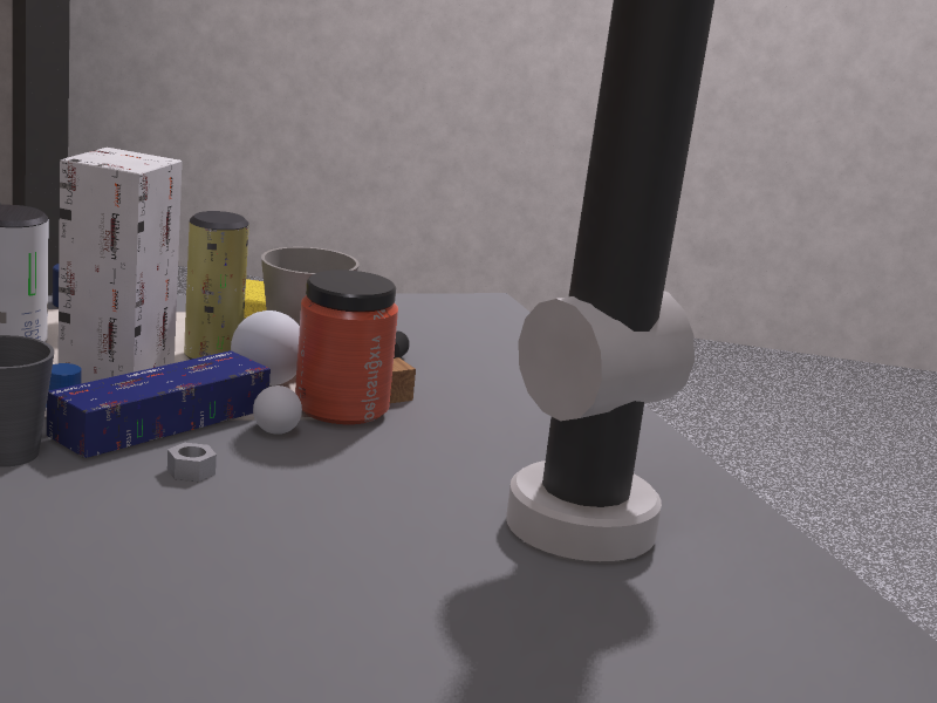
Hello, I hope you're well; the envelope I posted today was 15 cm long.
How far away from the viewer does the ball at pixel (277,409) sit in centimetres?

about 112.8 cm

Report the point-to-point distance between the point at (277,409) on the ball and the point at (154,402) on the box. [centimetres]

about 9.8 cm

